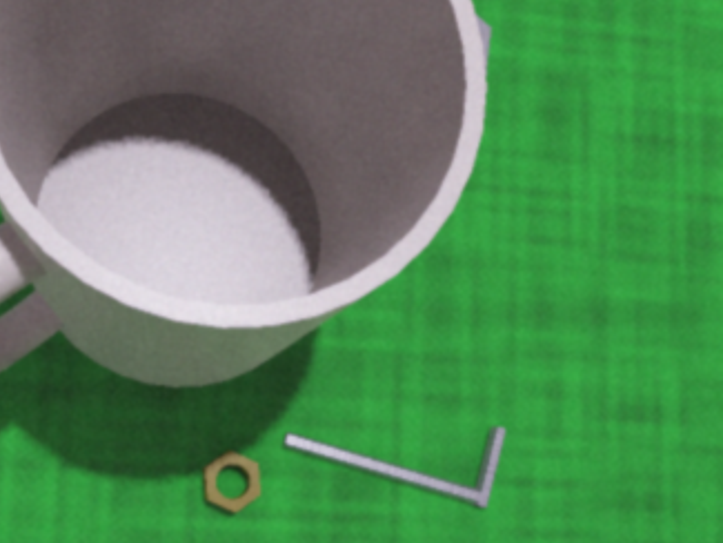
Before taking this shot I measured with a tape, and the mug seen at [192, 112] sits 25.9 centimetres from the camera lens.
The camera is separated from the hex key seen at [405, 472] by 25.5 centimetres.
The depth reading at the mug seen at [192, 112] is 25.9 centimetres.
